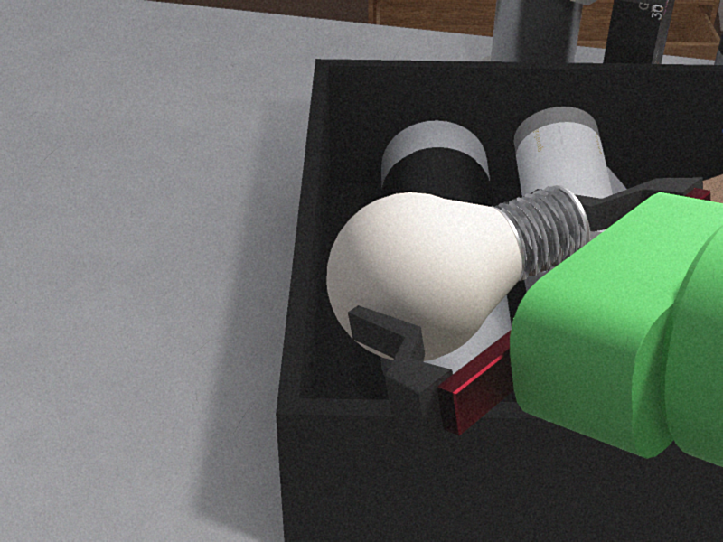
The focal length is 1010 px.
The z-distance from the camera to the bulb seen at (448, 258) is 286mm.
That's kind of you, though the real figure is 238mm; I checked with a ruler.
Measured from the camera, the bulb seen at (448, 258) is 238mm away.
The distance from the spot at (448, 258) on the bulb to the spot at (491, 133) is 501mm.
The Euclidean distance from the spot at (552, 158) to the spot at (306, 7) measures 2011mm.
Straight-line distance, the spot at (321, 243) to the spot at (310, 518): 199mm.
